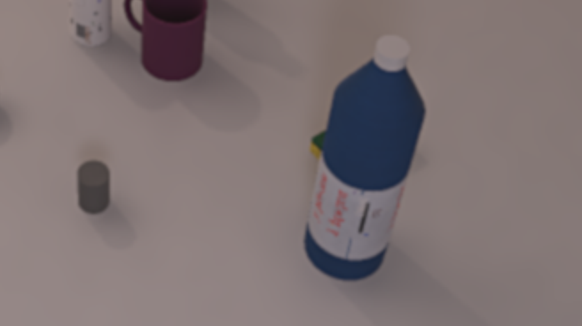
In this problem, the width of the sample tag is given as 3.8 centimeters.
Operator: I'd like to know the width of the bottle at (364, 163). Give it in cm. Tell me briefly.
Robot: I'd put it at 8.2 centimeters.
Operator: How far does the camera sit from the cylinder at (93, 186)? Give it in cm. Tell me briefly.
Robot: Approximately 124.2 centimeters.
